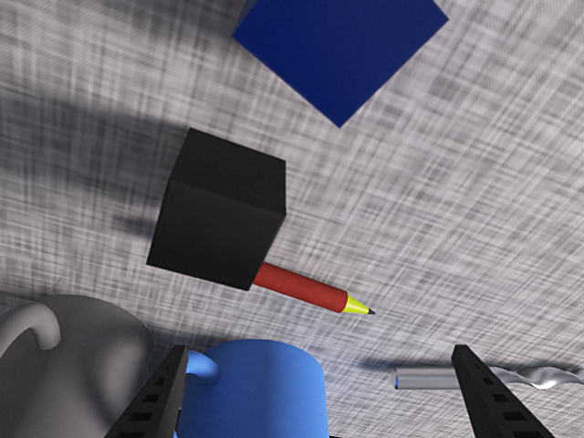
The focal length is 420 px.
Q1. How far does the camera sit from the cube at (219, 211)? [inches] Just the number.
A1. 4.9

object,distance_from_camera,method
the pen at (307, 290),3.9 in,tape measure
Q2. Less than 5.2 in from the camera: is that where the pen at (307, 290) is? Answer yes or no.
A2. yes

